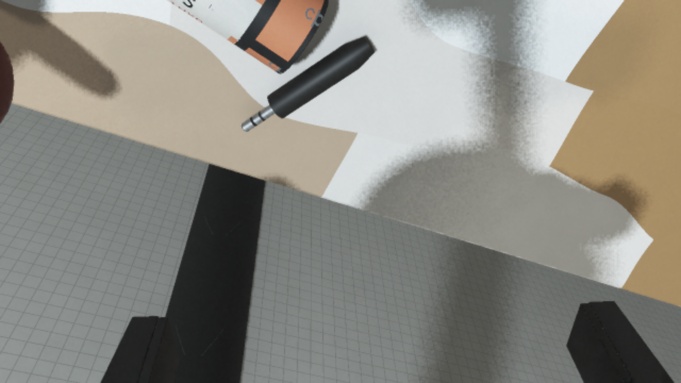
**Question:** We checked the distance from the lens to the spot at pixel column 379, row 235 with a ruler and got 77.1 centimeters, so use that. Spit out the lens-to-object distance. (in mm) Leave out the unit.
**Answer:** 771

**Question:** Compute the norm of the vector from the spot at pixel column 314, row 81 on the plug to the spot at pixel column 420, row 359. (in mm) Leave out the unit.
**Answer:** 503

